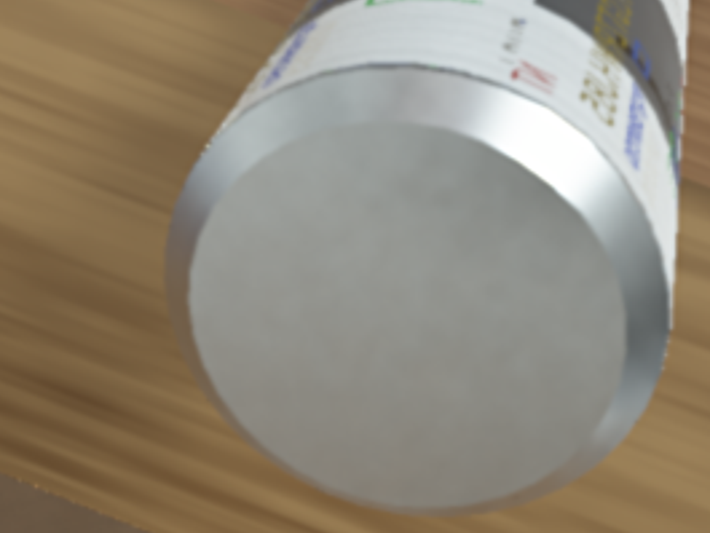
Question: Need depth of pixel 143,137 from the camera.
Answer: 318 mm

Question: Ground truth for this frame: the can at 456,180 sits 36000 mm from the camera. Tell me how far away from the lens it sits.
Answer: It looks closer to 158 mm, so I'd double-check that 36000 mm.

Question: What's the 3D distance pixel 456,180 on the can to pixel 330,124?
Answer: 13 mm

